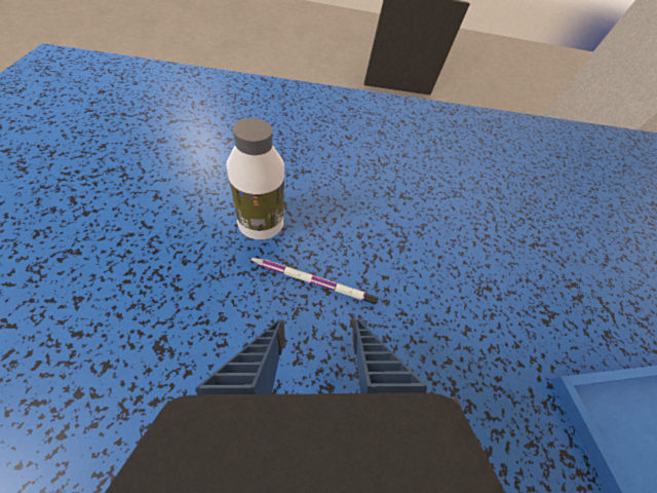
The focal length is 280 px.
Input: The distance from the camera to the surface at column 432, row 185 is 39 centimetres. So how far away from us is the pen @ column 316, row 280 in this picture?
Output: Approx. 27.2 centimetres.
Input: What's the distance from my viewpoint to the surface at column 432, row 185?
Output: 39 centimetres.
